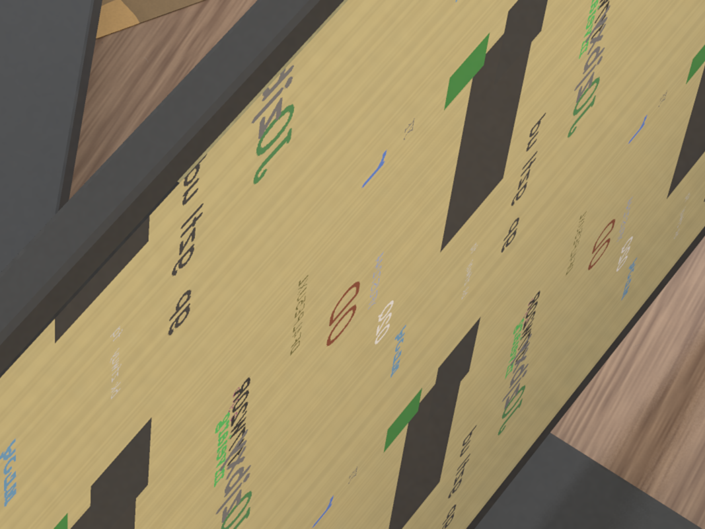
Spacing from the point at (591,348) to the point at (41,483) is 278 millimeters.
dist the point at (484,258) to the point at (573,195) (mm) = 39
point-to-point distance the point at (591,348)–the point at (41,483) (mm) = 278
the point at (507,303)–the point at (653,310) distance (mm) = 199
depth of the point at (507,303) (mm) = 582
